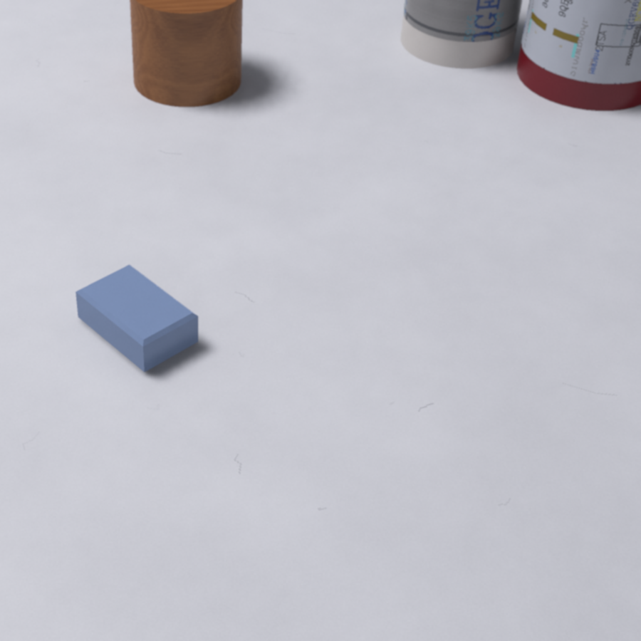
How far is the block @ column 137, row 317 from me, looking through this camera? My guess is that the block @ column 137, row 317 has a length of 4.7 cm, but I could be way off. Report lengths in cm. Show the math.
True size ≈ 4.2 cm
Opposite edges: (96, 281), (179, 351)
Apparent size = √((179 - 96)² + (351 - 281)²) = 109 px
Focal length ≈ 1150 px
Distance = focal length · true size / apparent size = 1150 · 4.2 / 109 = 44.3 cm
